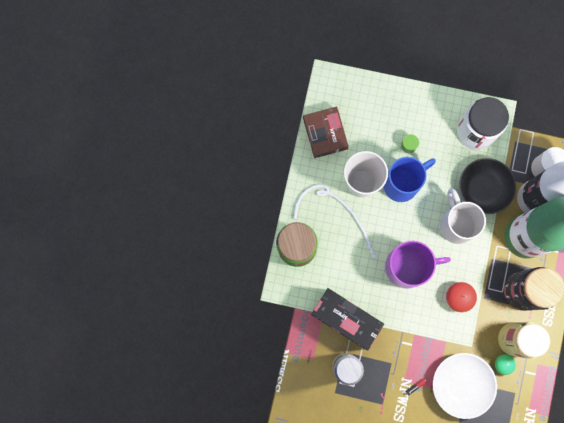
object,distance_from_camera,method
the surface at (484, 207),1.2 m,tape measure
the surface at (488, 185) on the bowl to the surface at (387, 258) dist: 0.2 m
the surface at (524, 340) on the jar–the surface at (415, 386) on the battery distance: 0.19 m
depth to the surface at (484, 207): 1.2 m
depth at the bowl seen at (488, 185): 1.21 m
